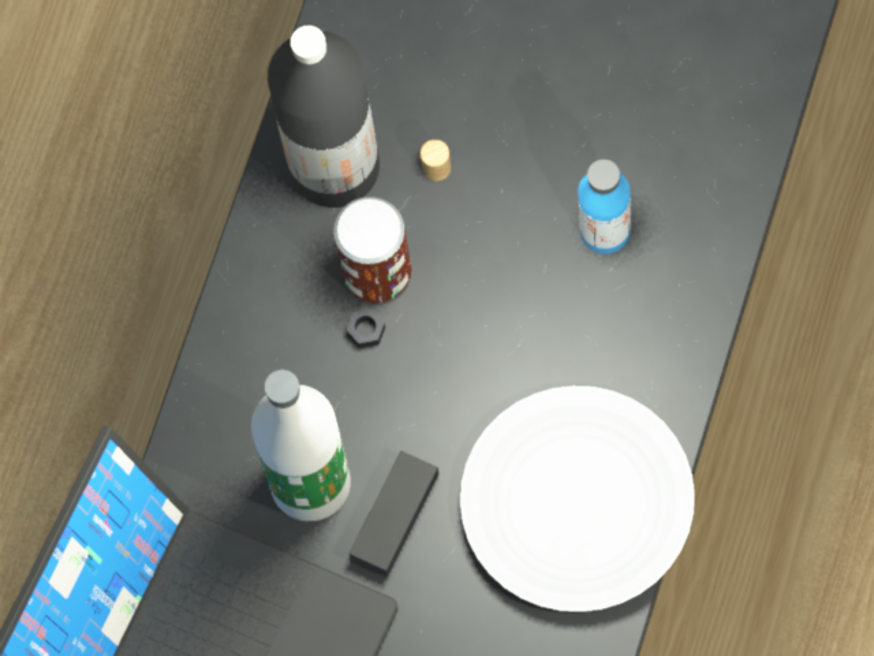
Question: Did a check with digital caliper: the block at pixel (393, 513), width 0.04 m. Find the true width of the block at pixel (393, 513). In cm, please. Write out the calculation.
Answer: Physical span = 4.0 cm (as stated)
So the width is 4.0 cm.
